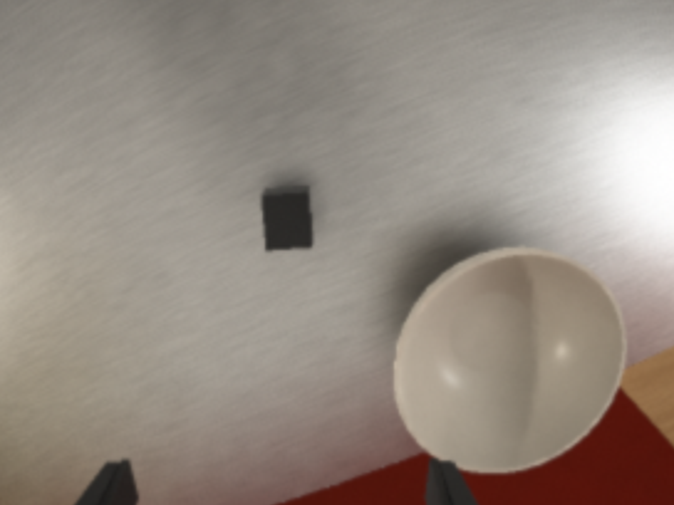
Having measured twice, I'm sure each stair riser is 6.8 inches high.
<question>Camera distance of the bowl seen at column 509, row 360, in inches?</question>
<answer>15.8</answer>
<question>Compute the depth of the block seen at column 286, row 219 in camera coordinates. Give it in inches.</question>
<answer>13.5</answer>
